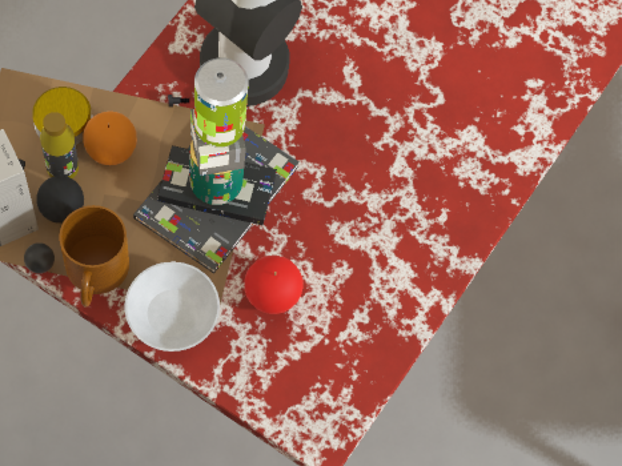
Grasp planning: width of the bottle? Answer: 0.04 metres
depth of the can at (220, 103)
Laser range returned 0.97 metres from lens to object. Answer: 0.97 metres
